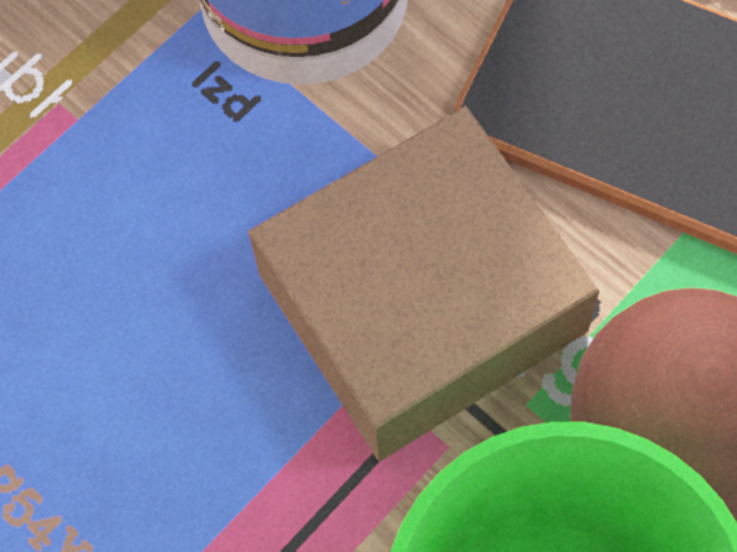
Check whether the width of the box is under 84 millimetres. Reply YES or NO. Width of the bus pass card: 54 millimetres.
YES

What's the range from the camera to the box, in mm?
426 millimetres

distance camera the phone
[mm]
474 millimetres

